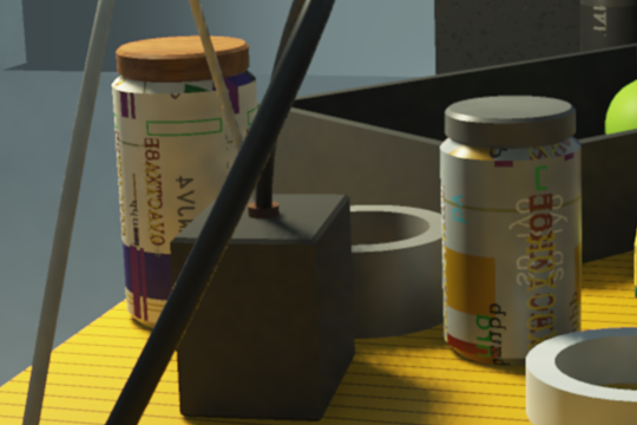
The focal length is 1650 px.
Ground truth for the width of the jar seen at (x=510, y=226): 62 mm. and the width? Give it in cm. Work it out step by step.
Physical size = 6.2 cm (from the question)
Answer: 6.2 cm
